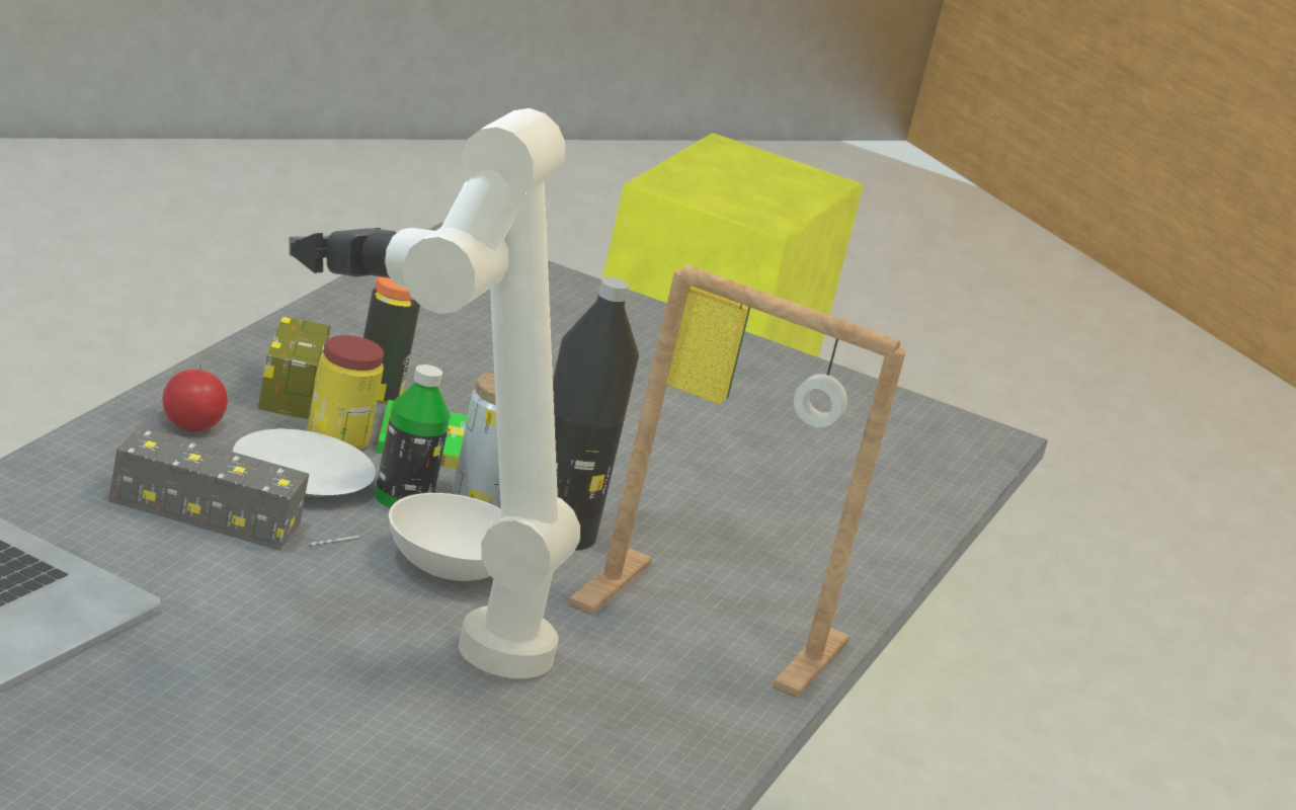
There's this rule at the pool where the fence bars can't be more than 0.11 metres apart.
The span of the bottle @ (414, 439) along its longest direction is 0.15 metres.
